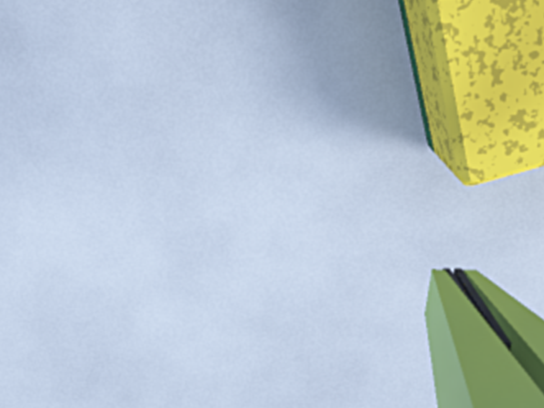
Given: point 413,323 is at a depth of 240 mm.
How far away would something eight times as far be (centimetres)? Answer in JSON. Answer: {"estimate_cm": 192}
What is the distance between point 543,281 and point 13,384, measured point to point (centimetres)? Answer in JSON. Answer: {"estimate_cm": 16.8}
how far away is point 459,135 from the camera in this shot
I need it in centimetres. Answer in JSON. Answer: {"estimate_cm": 18.5}
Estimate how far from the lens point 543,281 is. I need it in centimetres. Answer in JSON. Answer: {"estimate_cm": 23.8}
